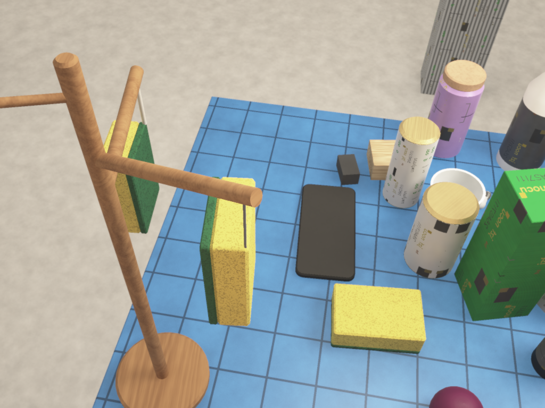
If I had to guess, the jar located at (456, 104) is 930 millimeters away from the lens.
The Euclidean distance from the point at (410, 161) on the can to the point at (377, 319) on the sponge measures 215 millimeters.
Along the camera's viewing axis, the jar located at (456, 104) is 792 millimeters out.
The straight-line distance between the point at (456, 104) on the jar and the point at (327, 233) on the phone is 260 millimeters.
